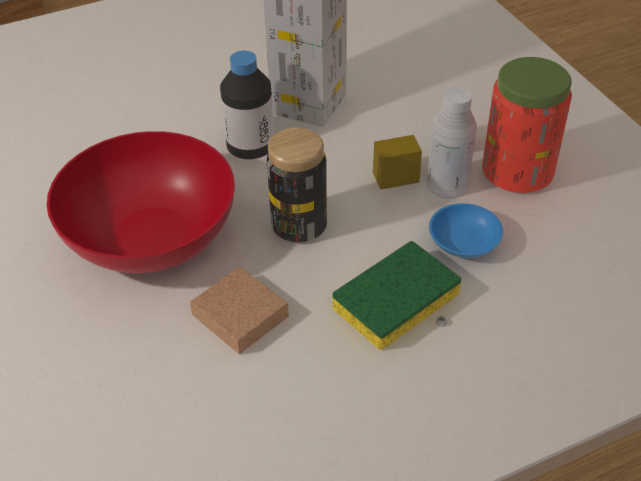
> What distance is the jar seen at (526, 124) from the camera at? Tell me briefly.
Roughly 38.7 inches from the viewpoint.
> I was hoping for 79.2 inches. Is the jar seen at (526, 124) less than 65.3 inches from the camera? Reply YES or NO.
YES
